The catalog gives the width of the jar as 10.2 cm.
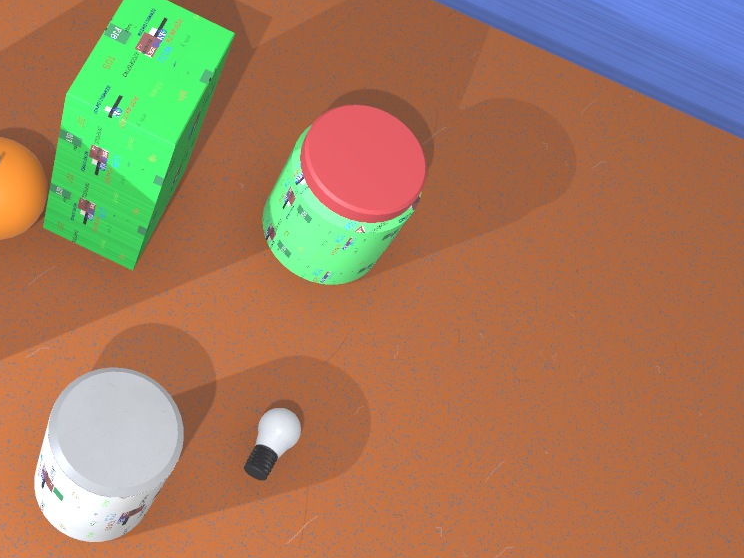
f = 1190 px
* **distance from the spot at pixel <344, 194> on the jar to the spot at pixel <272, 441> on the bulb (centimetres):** 19.2
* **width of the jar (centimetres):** 10.2
